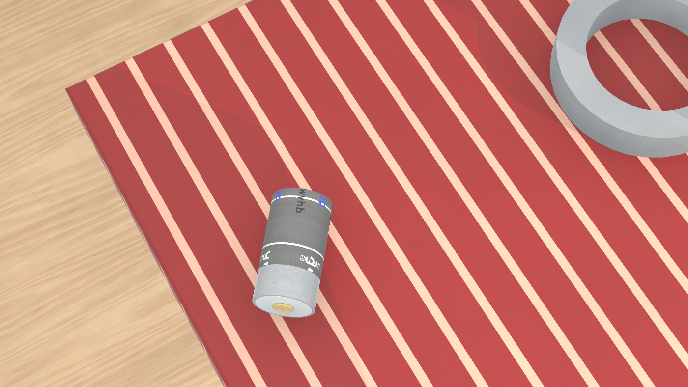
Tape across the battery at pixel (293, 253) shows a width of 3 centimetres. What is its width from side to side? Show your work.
Actual size = 3.0 cm (your figure)
No estimate is needed, so the answer is 3.0 cm.
